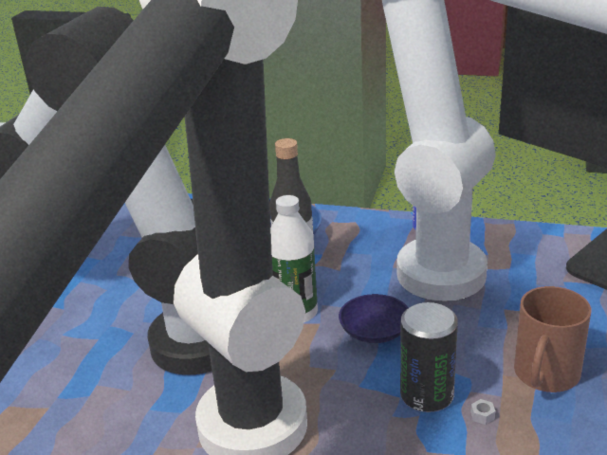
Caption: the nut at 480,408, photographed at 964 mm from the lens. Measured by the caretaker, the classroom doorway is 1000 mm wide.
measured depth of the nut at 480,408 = 964 mm
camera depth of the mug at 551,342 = 949 mm
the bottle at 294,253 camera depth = 1075 mm
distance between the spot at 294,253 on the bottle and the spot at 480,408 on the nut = 311 mm
